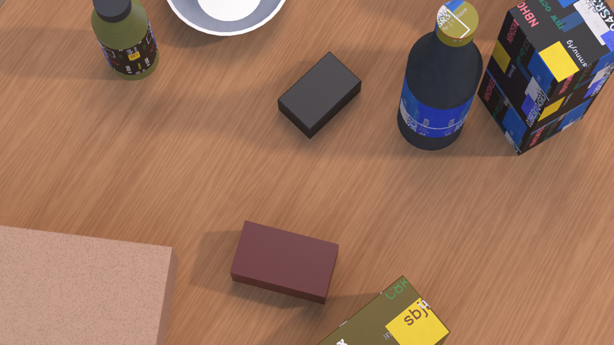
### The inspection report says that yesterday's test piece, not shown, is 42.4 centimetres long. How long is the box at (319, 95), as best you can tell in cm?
6.9 centimetres

